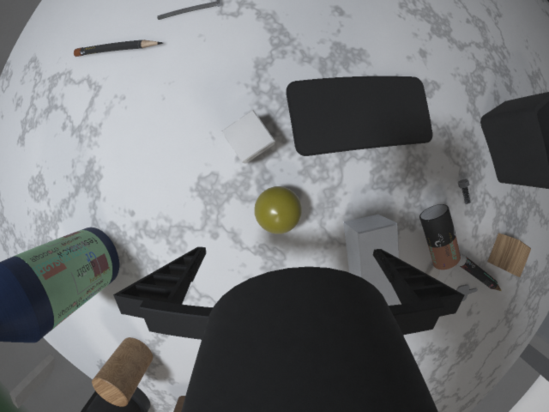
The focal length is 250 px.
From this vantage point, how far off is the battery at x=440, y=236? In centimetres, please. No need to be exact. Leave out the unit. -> 20
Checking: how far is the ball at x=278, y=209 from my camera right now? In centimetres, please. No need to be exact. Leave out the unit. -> 19
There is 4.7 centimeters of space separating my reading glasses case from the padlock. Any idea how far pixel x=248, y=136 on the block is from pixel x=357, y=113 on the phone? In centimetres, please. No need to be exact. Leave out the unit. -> 10
